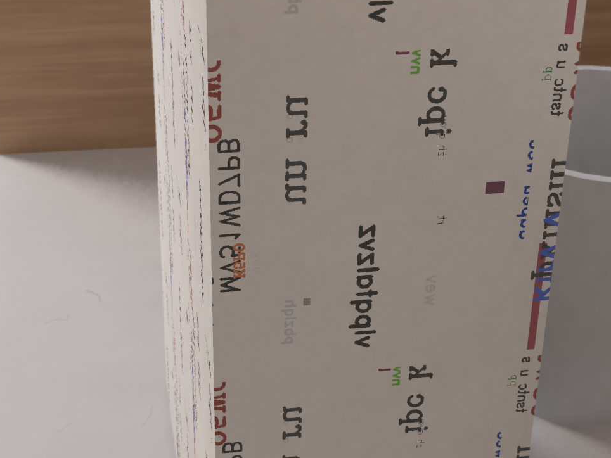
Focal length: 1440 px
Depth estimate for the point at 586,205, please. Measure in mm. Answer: 395
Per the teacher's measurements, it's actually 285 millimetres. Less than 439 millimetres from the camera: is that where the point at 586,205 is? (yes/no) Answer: Yes
